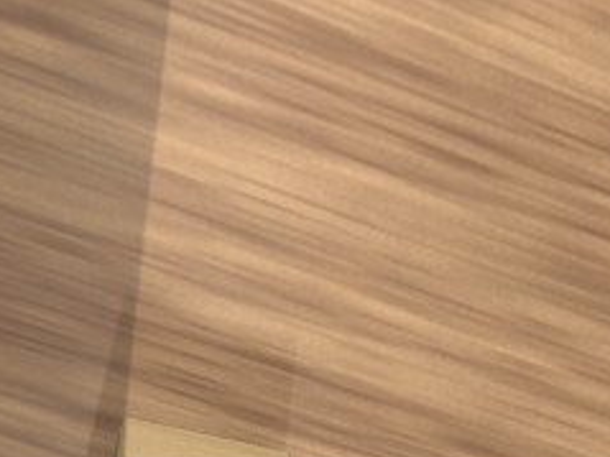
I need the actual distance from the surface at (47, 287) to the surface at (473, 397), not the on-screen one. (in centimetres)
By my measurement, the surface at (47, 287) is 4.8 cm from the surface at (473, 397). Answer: 4.8 cm.
